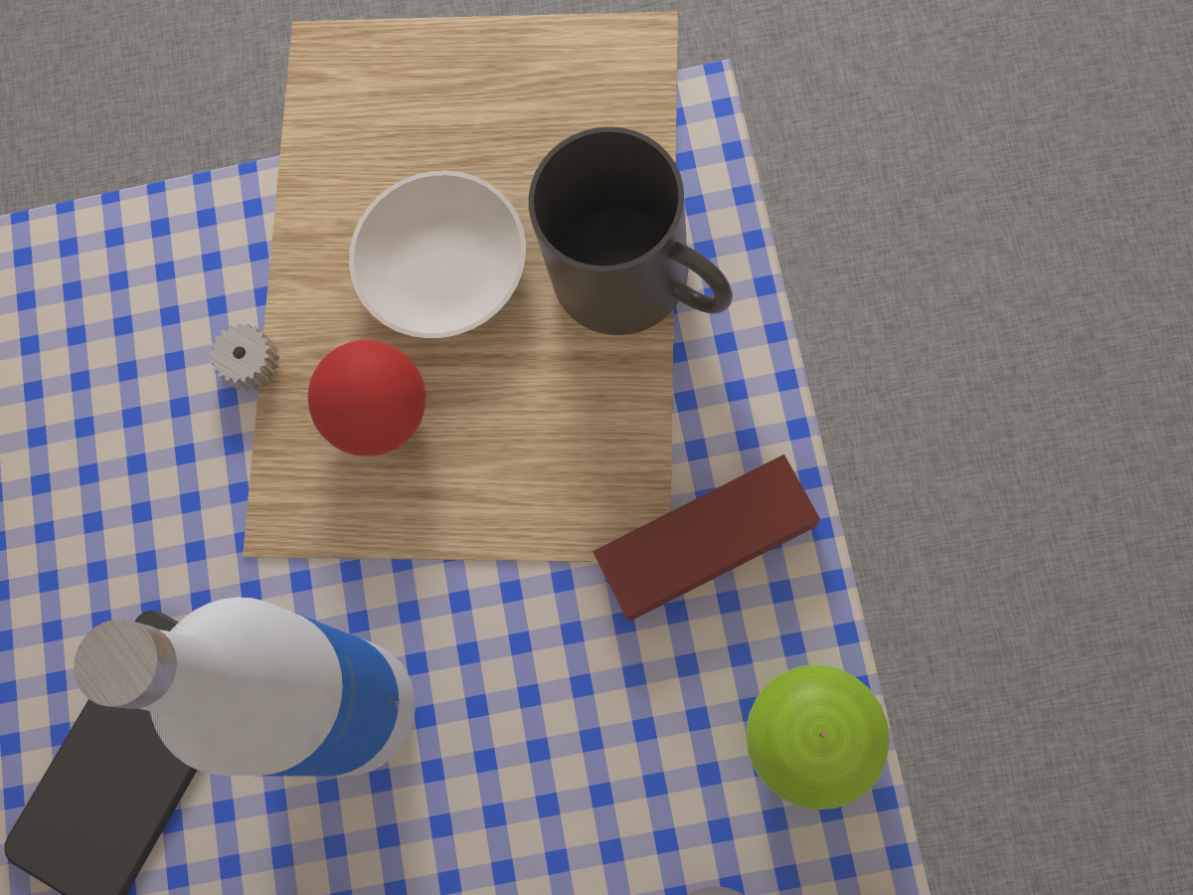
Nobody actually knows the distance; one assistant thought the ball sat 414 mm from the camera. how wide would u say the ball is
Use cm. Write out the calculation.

Distance ≈ 73.7 cm
Edges: (307, 398), (425, 398)
Size in pixels = 425 - 307 = 118 px
Focal length ≈ 1320 px
True size = distance · size in pixels / focal length = 73.7 · 118 / 1320 = 6.6 cm
